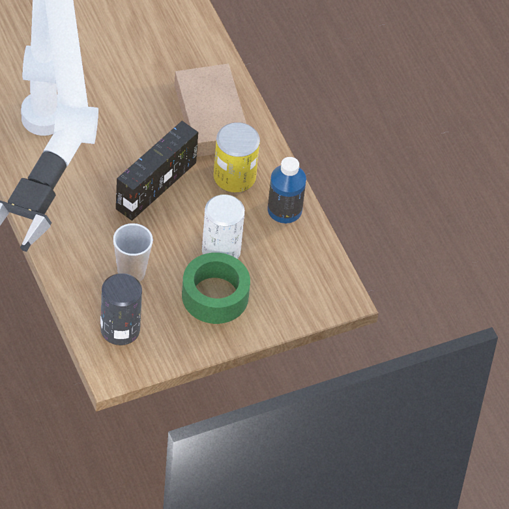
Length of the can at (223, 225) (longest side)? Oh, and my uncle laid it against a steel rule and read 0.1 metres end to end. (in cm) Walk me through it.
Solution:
Real span ≈ 10.0 cm (from the question)
So the length is 10.0 cm.
